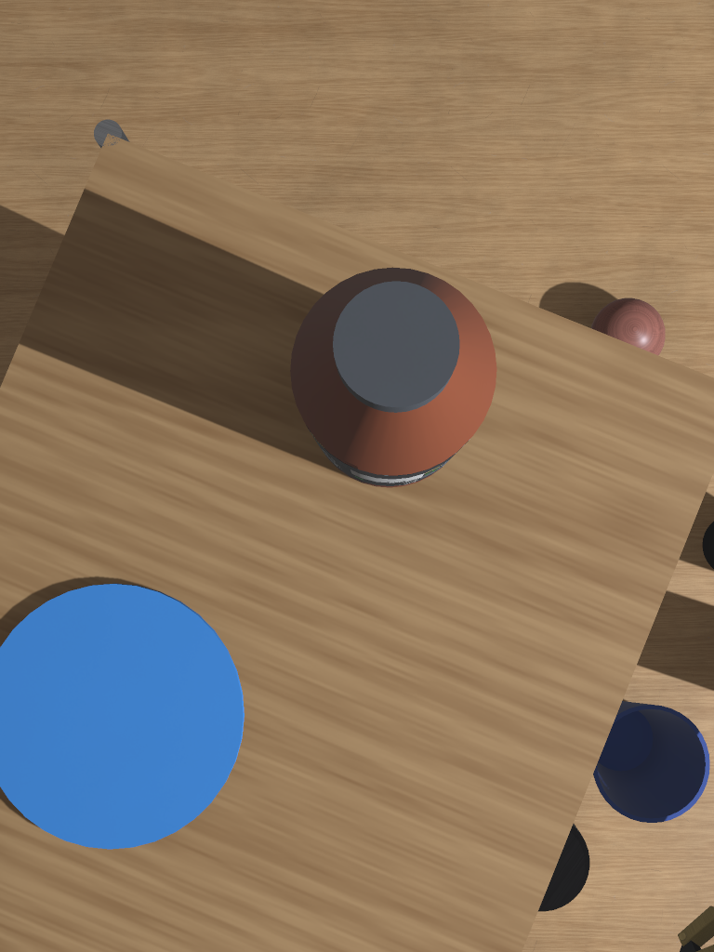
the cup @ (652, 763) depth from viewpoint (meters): 0.97
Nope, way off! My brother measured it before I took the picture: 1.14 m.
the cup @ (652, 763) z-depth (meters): 1.14
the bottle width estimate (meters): 0.07
